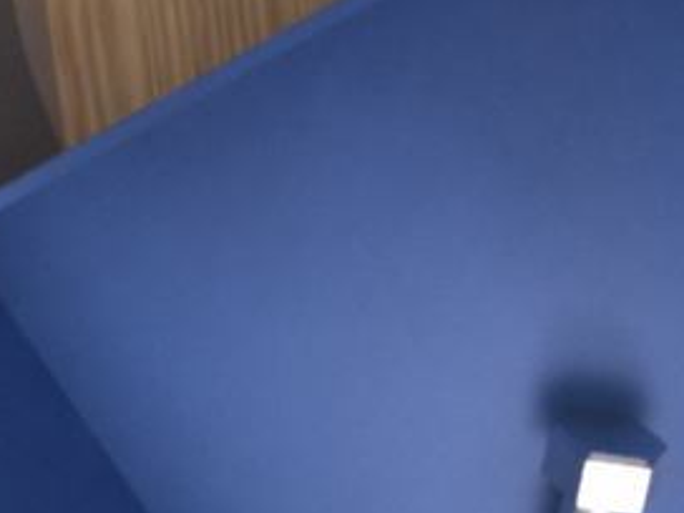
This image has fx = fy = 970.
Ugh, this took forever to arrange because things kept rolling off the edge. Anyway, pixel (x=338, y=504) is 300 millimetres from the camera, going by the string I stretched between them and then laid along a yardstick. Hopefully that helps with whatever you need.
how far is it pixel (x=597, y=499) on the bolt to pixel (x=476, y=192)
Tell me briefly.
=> 87 millimetres
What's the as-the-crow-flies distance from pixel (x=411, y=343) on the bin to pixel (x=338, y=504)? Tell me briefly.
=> 56 millimetres
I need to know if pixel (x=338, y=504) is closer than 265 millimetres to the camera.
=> no
